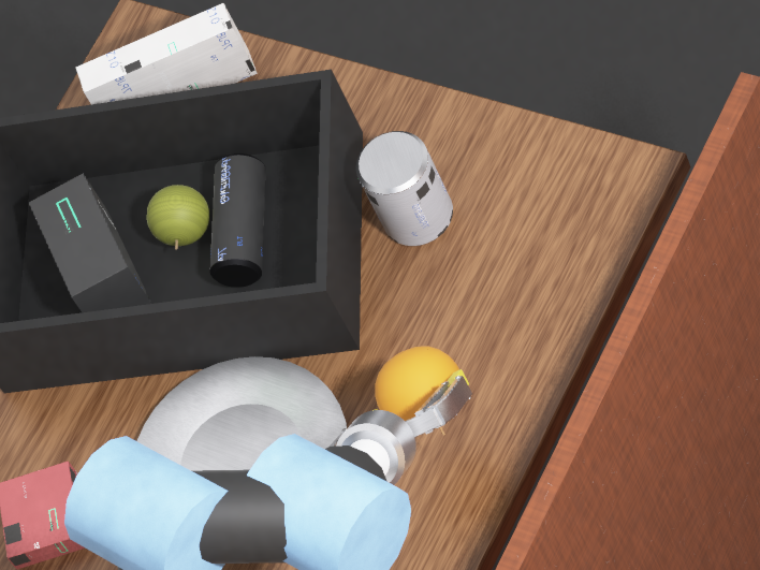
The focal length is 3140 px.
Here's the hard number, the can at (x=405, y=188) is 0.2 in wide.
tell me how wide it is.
That 0.2 in doesn't fit this picture. I'd estimate 0.2 feet.

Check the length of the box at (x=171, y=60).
0.6 feet

